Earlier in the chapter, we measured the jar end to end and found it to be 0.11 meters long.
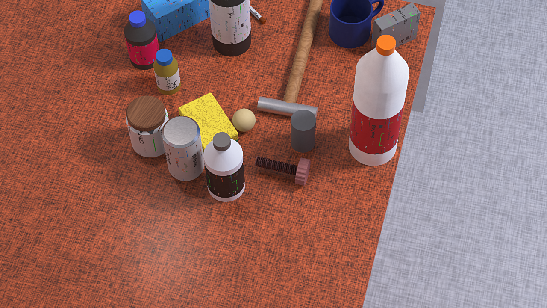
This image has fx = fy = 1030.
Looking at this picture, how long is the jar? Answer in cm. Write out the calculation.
Real size ~ 11.0 cm (your figure)
So the length is 11.0 cm.
